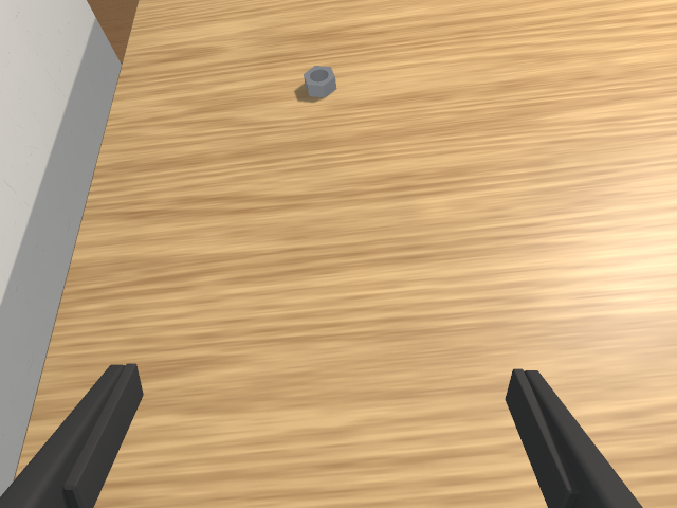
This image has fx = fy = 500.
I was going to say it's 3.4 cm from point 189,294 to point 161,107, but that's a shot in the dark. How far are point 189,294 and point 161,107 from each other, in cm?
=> ~15.5 cm
